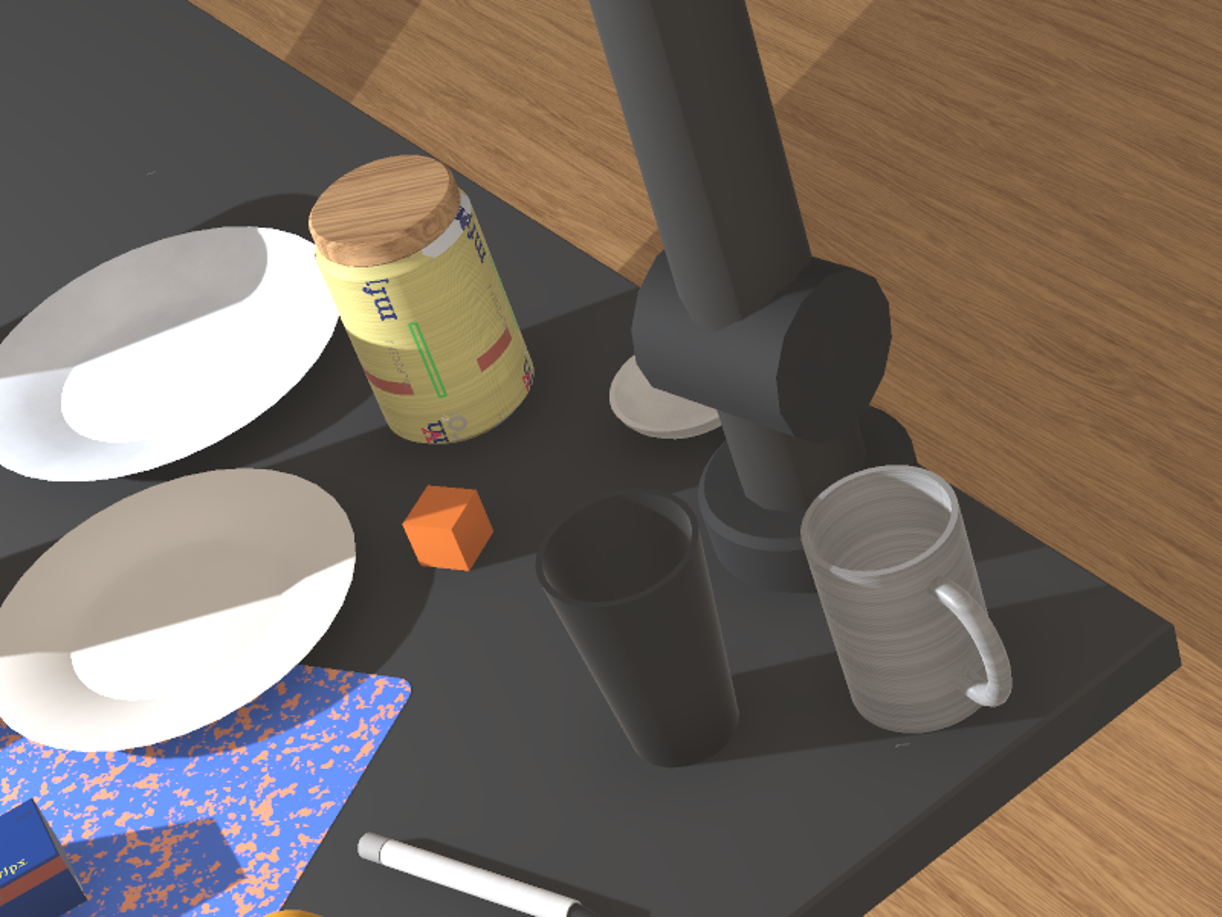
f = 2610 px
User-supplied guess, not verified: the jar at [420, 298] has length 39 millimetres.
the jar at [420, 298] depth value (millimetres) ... 1308
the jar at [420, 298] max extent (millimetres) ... 152
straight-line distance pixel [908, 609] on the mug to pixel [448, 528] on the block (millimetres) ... 283
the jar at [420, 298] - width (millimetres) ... 82
